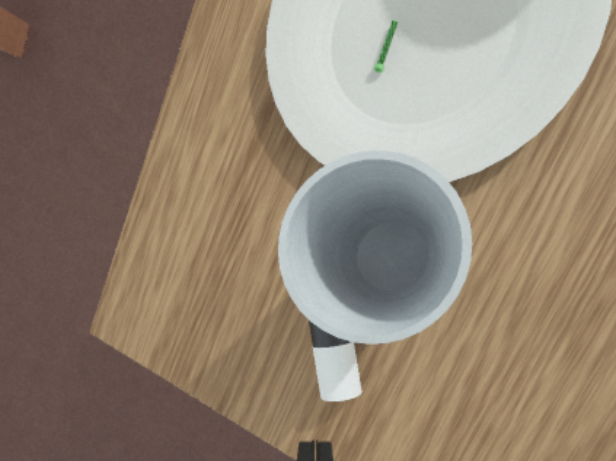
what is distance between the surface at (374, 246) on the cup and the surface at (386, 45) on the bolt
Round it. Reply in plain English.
From the surface at (374, 246) on the cup to the surface at (386, 45) on the bolt it is 12 cm.
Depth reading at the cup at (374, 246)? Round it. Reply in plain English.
Along the camera's viewing axis, the cup at (374, 246) is 24 cm out.
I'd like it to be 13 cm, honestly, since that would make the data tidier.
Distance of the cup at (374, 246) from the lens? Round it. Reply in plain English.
The z-distance from the camera to the cup at (374, 246) is 24 cm.
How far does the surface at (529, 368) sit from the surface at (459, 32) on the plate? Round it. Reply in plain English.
As the crow flies, the surface at (459, 32) on the plate to the surface at (529, 368) is 20 cm.
